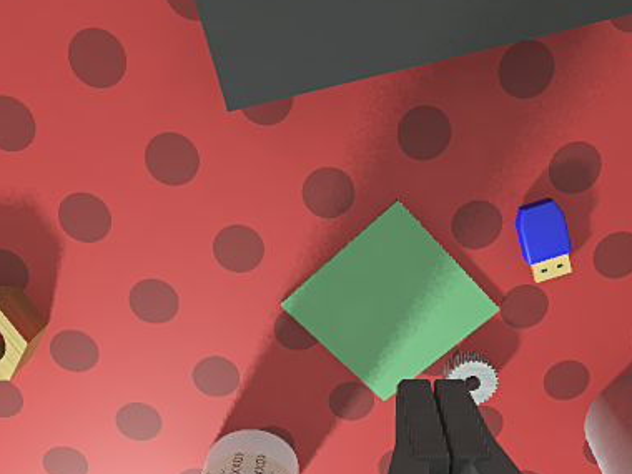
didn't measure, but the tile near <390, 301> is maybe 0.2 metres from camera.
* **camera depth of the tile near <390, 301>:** 0.22 metres.
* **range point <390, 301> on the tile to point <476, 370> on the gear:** 0.05 metres.
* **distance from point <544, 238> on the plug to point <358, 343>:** 0.08 metres.
